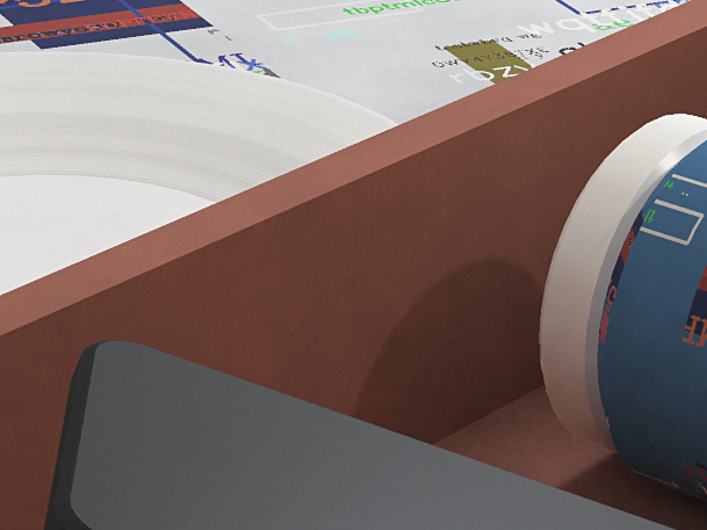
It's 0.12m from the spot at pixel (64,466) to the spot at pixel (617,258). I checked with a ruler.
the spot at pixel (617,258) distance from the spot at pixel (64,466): 0.12m
